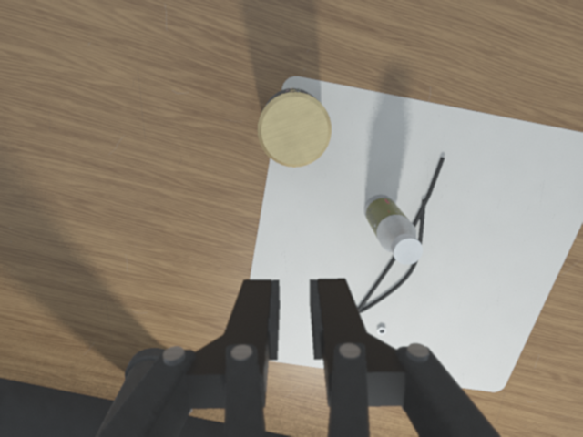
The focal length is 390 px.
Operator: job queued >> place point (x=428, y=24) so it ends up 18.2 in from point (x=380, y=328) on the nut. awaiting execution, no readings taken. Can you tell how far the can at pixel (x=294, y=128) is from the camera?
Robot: 15.2 in.
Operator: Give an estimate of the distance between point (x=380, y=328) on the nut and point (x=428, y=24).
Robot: 16.4 in.
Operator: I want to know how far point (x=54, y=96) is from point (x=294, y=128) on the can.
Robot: 12.3 in.
